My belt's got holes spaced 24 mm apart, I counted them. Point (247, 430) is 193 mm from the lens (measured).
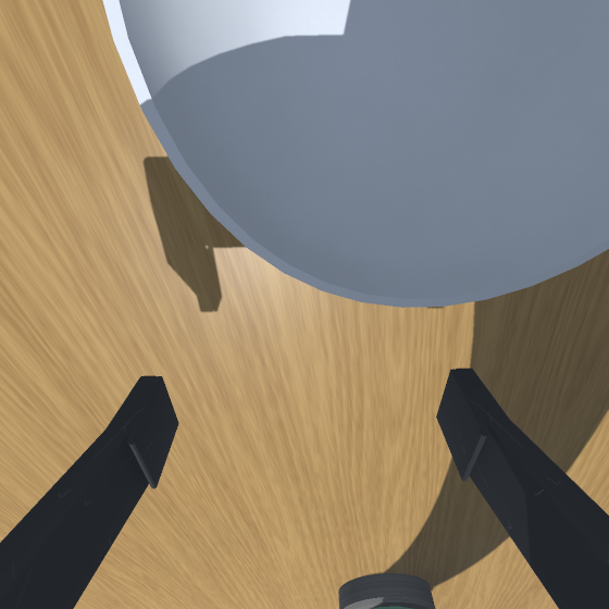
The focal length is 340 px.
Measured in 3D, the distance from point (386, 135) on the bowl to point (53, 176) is 112 mm.
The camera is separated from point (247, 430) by 193 mm.
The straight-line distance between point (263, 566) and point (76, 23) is 373 mm.
